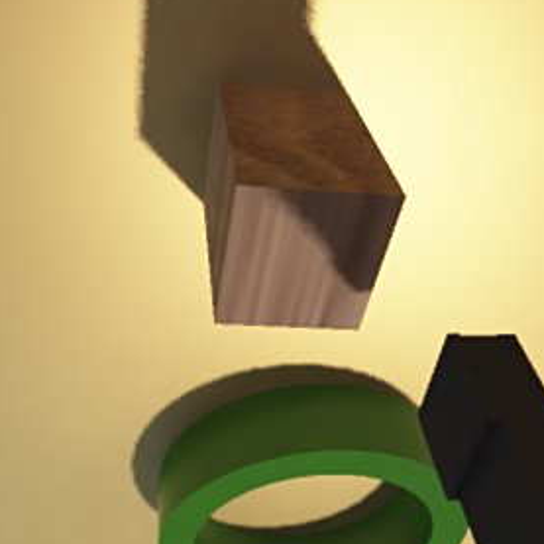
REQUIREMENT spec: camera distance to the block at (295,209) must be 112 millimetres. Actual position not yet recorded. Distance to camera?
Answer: 102 millimetres
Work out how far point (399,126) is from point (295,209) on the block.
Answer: 51 millimetres
